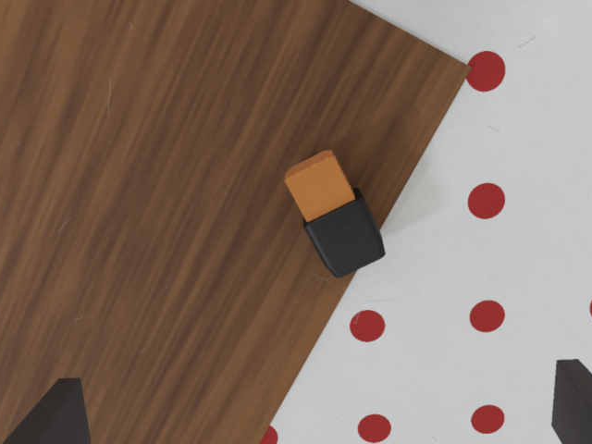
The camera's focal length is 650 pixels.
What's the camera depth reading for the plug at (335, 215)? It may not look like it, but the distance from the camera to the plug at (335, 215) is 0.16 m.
0.16 m
